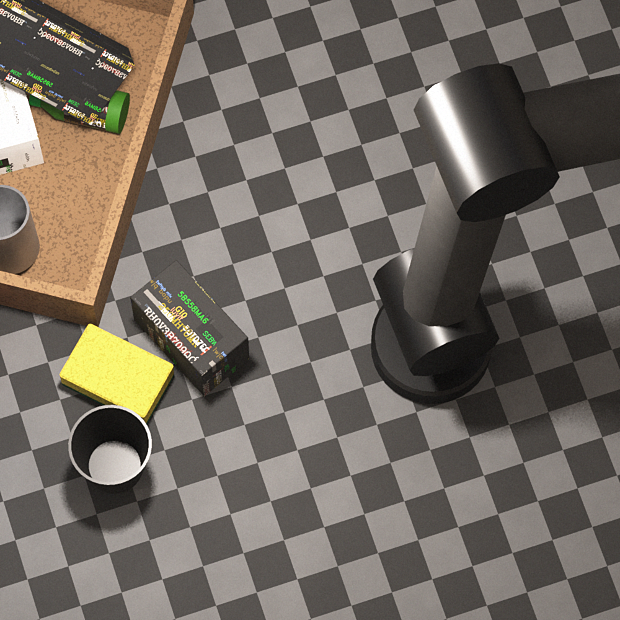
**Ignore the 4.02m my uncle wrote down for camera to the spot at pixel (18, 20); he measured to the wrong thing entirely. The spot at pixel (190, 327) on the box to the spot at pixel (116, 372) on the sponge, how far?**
0.1m

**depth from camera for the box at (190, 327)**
3.01m

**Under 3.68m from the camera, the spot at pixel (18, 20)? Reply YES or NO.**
YES

